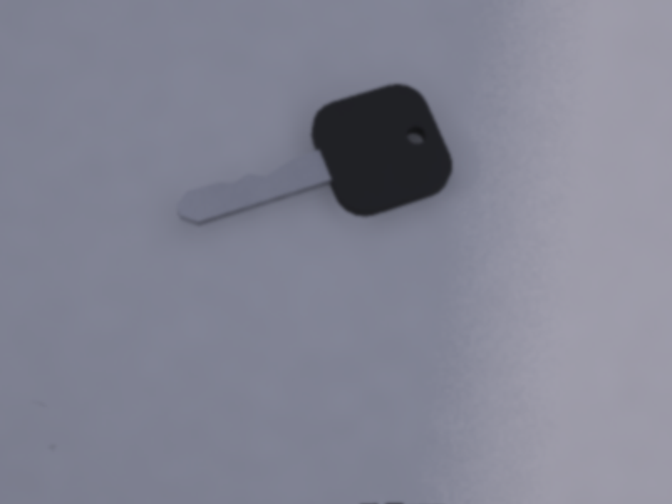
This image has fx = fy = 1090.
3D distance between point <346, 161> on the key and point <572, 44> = 6.2 centimeters
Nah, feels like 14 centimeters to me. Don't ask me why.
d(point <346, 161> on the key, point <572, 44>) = 6.2 centimeters
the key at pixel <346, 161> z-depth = 22.7 centimeters
